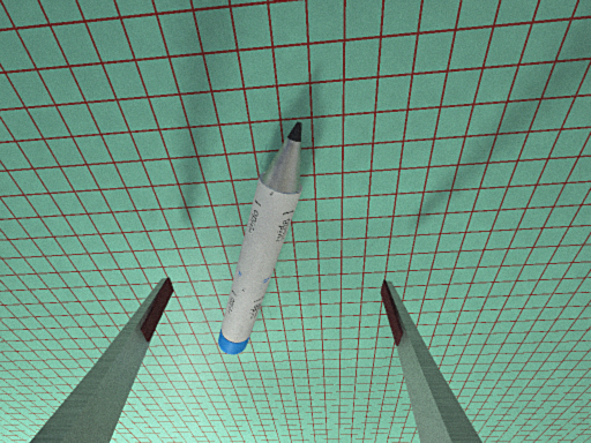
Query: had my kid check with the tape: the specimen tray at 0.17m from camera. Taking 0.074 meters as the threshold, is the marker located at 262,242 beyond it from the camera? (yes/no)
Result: Yes.
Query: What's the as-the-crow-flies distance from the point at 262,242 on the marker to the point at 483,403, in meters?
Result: 0.239 meters.
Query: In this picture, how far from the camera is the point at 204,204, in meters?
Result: 0.125 meters.
